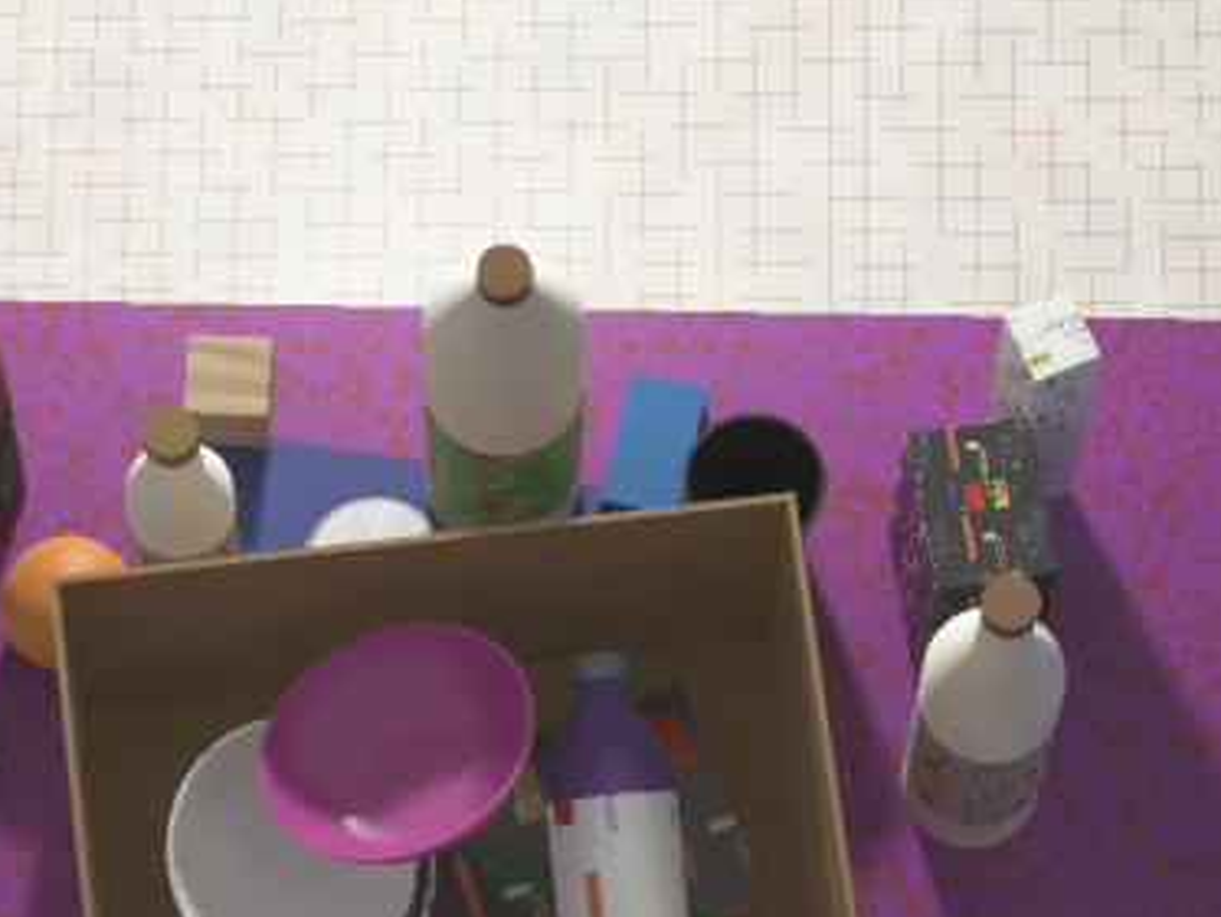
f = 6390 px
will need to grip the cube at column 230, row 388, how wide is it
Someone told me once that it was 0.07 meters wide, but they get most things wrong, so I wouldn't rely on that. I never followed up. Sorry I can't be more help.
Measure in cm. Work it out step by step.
Distance ≈ 361.3 cm
Edges: (188, 388), (273, 393)
Apparent size = sqrt((273 - 188)^2 + (393 - 388)^2) = 85 px
Real size = distance * apparent size / focal length = 361.3 * 85 / 6390 = 4.8 cm
